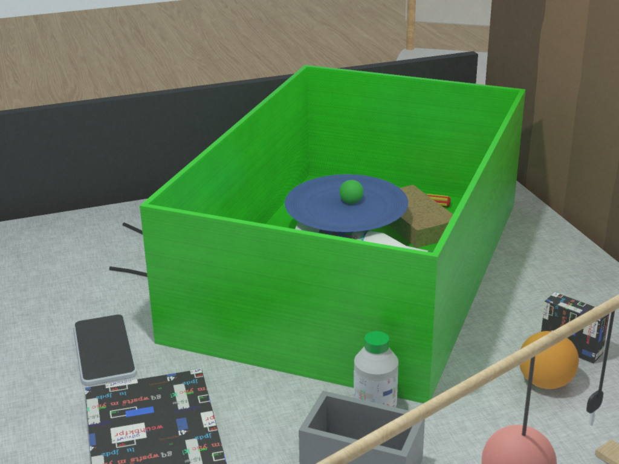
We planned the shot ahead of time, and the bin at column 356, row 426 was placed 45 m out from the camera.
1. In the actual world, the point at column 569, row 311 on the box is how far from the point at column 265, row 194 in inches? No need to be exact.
roughly 23 in
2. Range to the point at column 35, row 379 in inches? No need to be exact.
roughly 51 in
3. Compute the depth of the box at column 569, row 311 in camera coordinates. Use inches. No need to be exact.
roughly 51 in
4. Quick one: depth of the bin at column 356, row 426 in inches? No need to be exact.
It looks closer to 45 in, so I'd double-check that 45 m.
